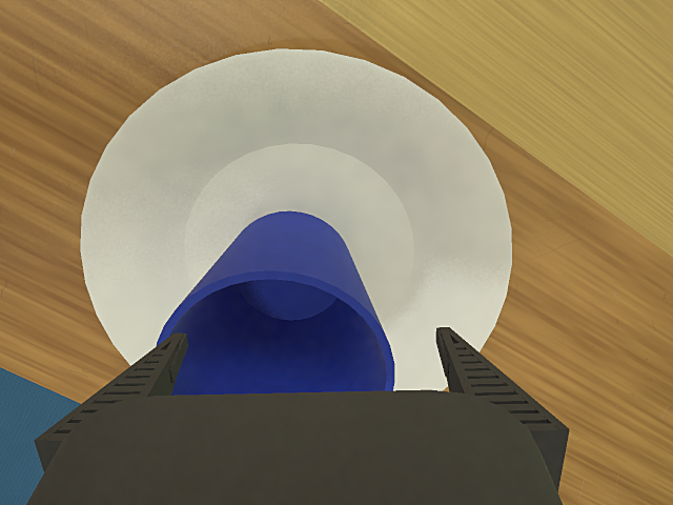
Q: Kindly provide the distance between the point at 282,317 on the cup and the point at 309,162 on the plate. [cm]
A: 7.7
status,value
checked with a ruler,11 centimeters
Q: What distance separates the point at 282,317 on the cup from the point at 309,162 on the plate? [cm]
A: 11
